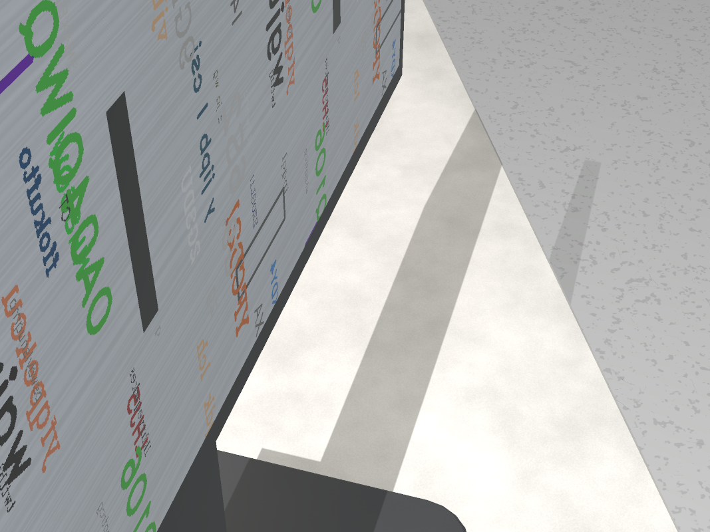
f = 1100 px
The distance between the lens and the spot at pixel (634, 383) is 1.418m.
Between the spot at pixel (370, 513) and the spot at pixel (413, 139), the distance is 0.327m.
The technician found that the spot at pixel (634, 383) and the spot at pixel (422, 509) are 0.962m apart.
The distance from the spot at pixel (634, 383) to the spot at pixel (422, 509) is 0.962m.
